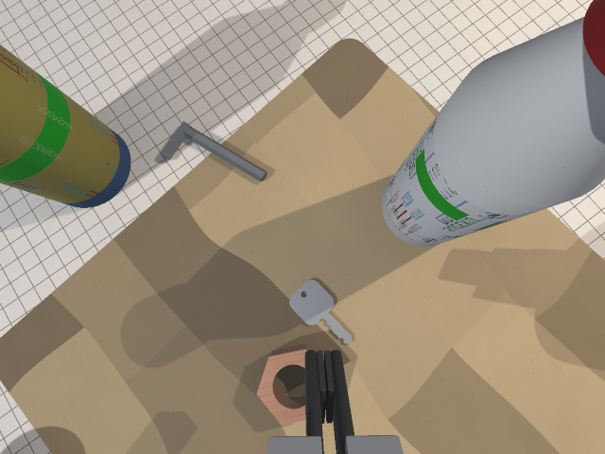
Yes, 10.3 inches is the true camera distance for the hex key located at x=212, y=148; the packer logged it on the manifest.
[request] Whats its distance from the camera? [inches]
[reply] 10.3
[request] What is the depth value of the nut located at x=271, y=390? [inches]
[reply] 8.6
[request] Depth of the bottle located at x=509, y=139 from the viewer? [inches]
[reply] 4.2
